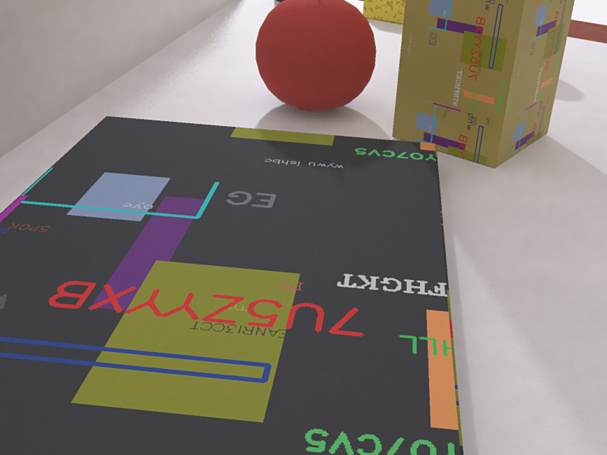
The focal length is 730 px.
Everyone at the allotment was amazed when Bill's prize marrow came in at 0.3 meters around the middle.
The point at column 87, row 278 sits 0.244 meters from the camera.
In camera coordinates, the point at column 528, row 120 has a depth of 0.384 meters.
